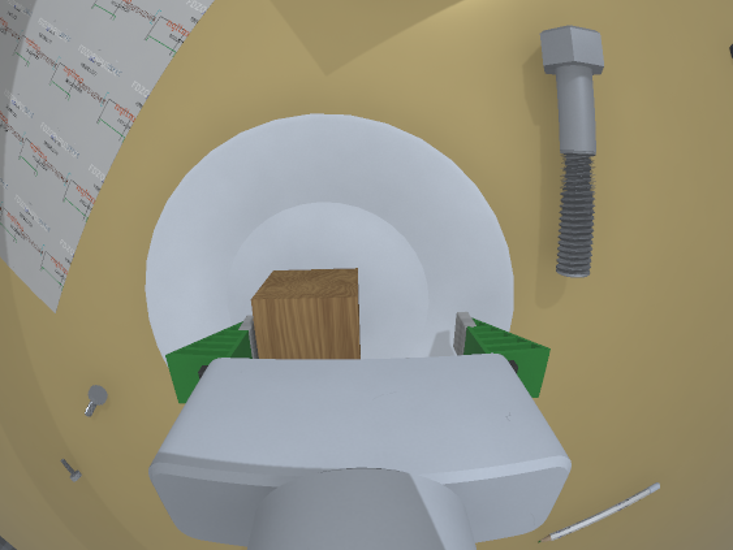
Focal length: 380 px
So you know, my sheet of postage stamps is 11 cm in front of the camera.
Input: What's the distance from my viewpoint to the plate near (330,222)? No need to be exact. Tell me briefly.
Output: Somewhere near 18 cm.
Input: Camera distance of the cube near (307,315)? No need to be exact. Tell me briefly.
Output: Maybe 15 cm.
